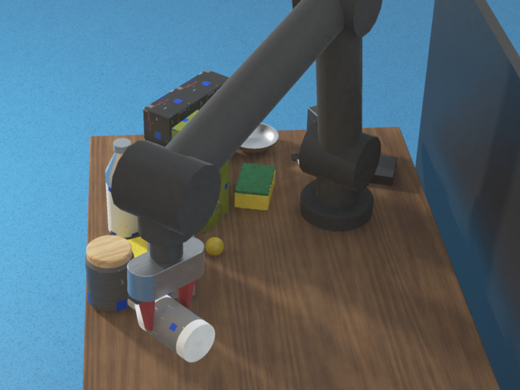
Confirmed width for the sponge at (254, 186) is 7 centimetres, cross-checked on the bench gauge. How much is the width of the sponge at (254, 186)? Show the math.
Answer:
Actual span ≈ 7.0 cm (given)
Answer: 7.0 cm
